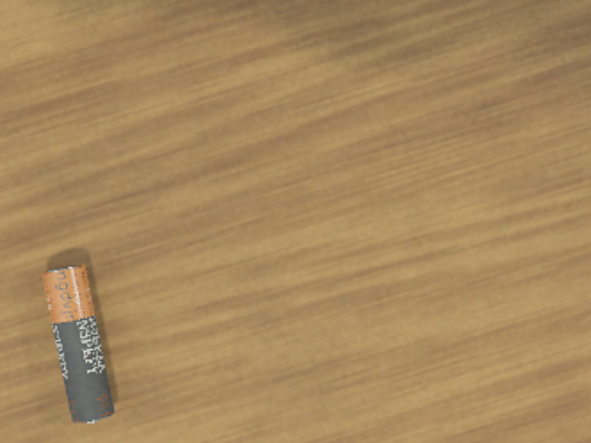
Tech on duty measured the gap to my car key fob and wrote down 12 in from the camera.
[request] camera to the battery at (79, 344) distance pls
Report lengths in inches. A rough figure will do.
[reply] Approximately 14 in.
